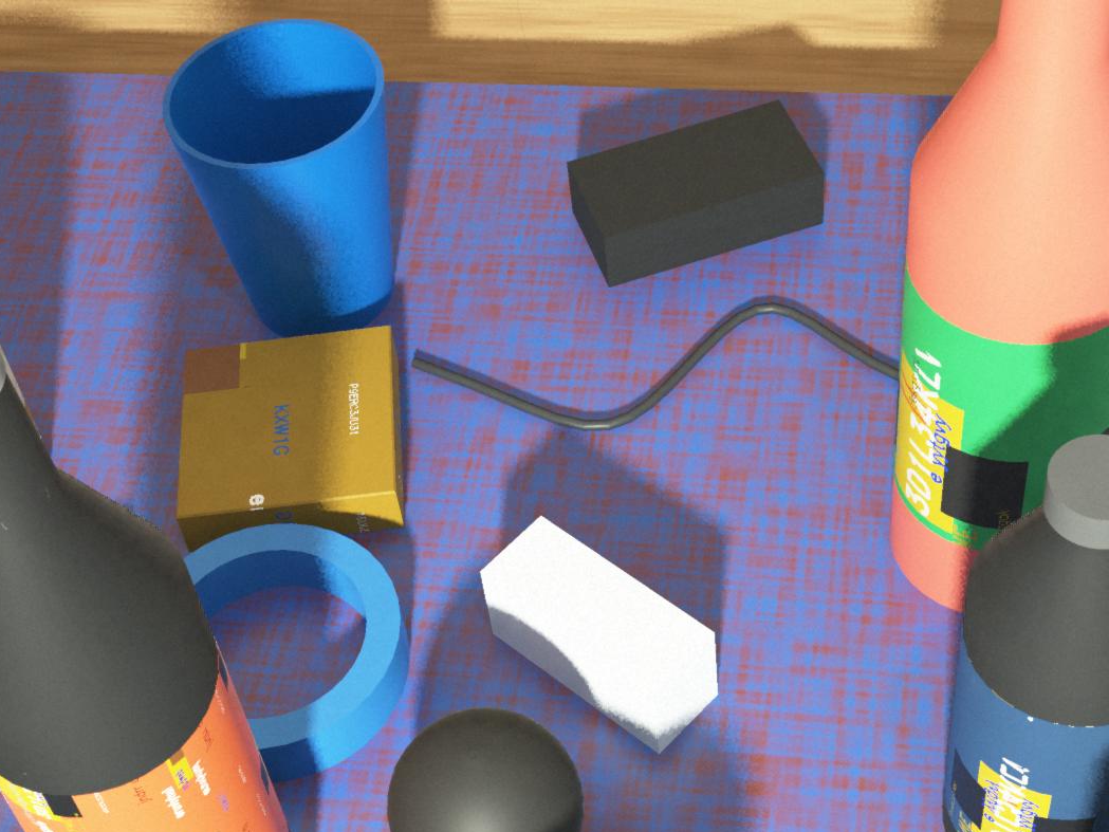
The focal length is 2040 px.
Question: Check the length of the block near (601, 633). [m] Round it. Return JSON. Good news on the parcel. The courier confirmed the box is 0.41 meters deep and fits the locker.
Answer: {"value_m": 0.09}

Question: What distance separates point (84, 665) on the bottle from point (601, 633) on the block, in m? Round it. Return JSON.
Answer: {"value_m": 0.23}

